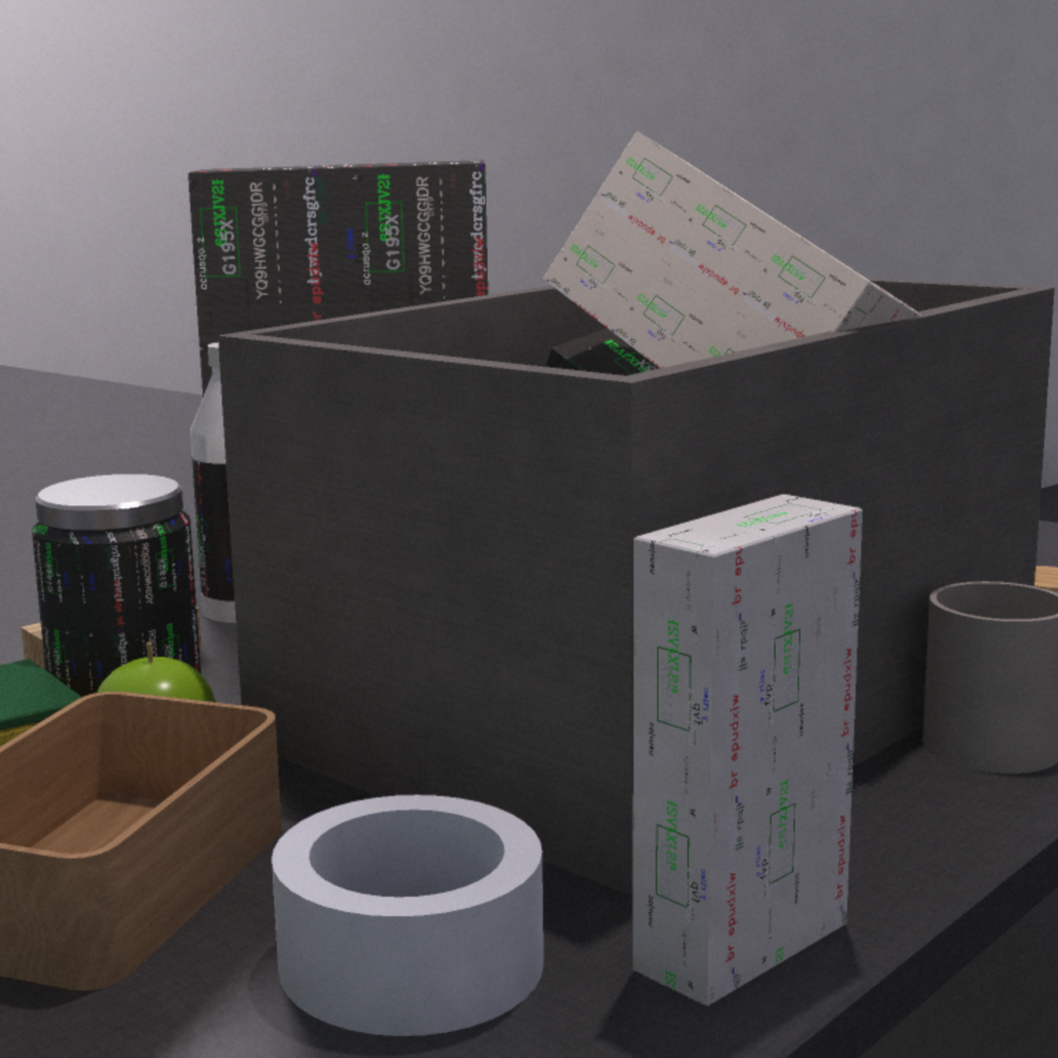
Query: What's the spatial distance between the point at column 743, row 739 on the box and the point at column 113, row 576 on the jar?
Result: I get 41.2 cm.
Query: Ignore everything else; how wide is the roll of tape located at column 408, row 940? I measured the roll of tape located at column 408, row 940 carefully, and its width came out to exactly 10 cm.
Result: It's 10 cm.
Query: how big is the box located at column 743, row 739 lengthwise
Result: 18.1 cm end to end.
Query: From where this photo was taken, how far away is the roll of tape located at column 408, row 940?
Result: The depth is 57.2 cm.
